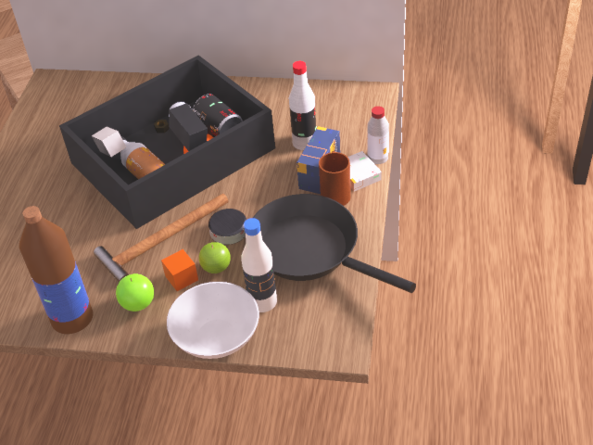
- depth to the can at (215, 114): 212cm
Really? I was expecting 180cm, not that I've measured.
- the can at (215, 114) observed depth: 212cm
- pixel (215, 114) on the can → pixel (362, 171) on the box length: 37cm
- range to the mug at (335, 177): 198cm
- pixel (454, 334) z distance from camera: 265cm
